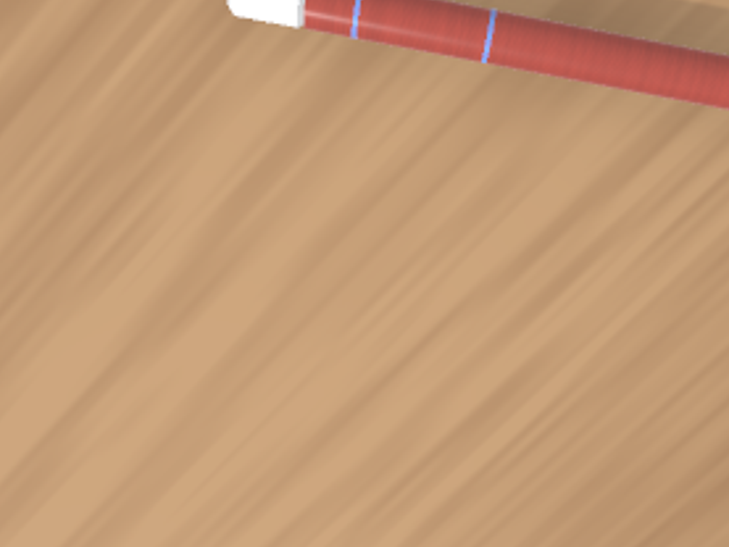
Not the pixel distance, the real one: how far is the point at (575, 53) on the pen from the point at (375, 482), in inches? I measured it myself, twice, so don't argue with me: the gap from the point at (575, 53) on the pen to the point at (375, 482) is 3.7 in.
3.7

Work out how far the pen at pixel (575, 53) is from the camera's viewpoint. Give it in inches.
7.2

